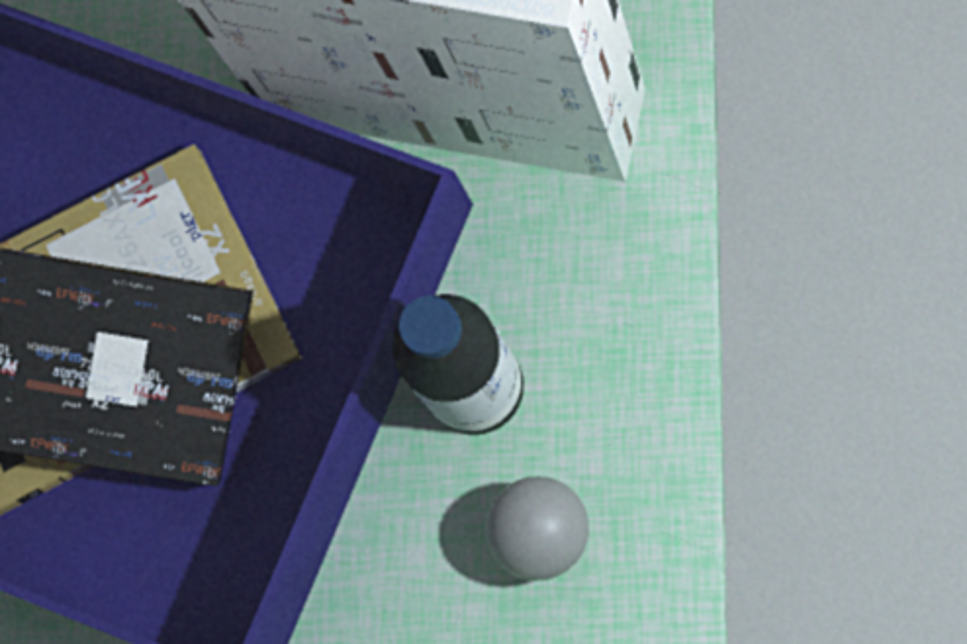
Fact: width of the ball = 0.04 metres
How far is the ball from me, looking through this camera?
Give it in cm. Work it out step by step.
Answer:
True size ≈ 4.0 cm (given)
Edge pixels: (486, 528), (588, 528)
Apparent size = 588 − 486 = 102 px
Focal length ≈ 2990 px
Distance = focal length × true size / apparent size = 2990 × 4.0 / 102 = 117.3 cm
